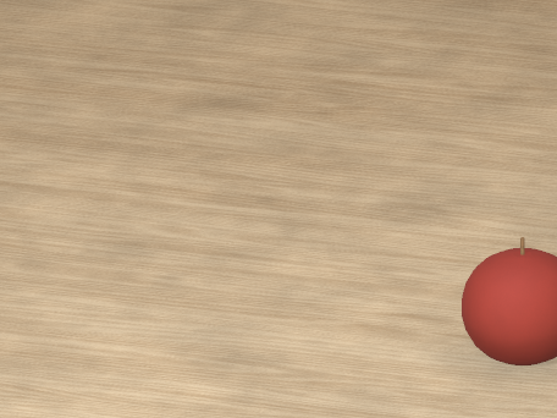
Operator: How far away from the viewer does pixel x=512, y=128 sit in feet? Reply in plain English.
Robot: The camera sees pixel x=512, y=128 at a depth of 15 ft.
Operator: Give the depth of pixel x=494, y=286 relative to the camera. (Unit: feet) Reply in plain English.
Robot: Pixel x=494, y=286 is at a depth of 13.7 ft.
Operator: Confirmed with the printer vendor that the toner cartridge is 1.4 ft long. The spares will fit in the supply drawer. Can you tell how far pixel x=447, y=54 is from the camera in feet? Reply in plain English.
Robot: Pixel x=447, y=54 sits 15.5 ft from the camera.
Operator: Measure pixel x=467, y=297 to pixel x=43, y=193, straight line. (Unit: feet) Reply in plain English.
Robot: Measured in 3D, the distance from pixel x=467, y=297 to pixel x=43, y=193 is 1.3 ft.
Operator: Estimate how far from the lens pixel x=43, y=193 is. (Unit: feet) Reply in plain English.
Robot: Pixel x=43, y=193 has a depth from the camera of 14.7 ft.
